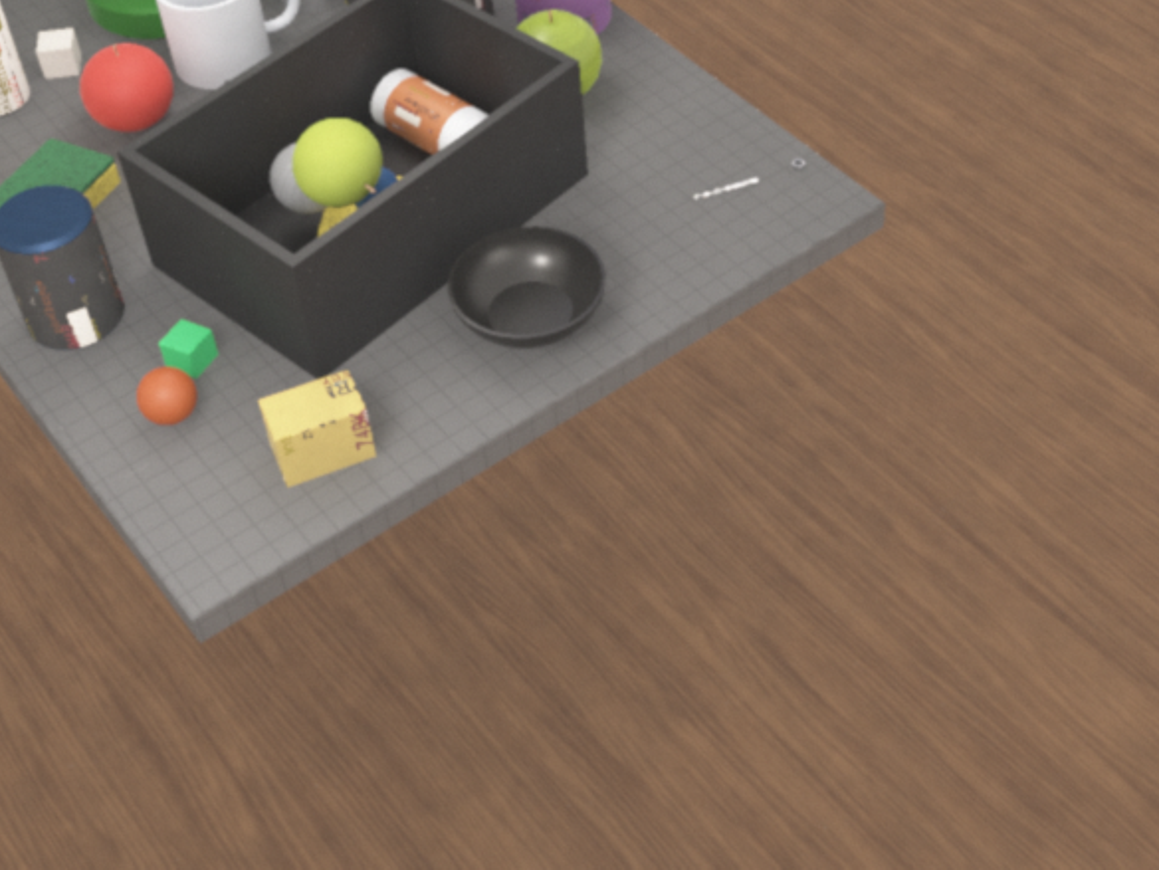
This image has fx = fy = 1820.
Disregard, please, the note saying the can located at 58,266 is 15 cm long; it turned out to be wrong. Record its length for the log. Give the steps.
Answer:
Depth ≈ 137.0 cm
Endpoints: (29, 188), (85, 345)
Apparent span = √((85 − 29)² + (345 − 188)²) = 167 px
Real span = depth × apparent span ÷ focal length = 137.0 × 167 ÷ 1820 = 12.6 cm
